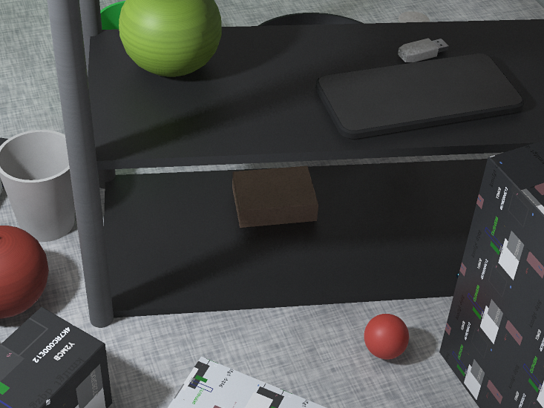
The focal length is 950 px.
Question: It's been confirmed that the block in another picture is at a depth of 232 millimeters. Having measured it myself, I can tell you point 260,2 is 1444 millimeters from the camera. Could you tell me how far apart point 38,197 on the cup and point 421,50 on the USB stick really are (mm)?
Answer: around 428 millimeters

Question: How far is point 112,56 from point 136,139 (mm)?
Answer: around 134 millimeters

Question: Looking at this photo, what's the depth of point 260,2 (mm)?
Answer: 1444 millimeters

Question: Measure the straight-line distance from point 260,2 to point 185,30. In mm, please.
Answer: around 587 millimeters

